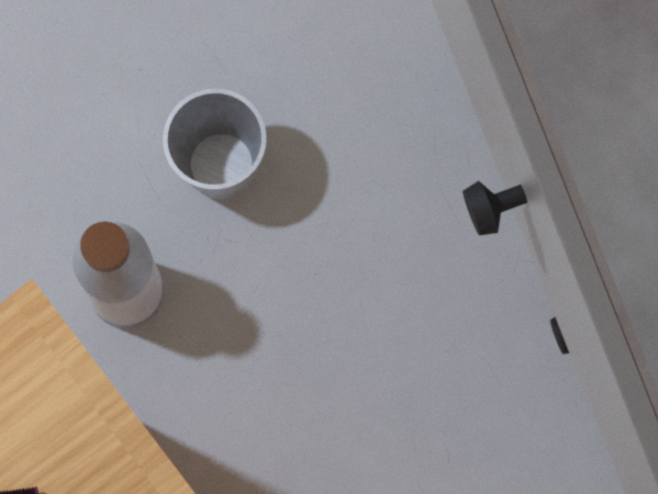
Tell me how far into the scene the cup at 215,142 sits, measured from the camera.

2.15 m

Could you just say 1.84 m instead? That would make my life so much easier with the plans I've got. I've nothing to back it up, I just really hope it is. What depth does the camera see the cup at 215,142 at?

2.15 m

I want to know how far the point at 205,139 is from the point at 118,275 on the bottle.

0.18 m

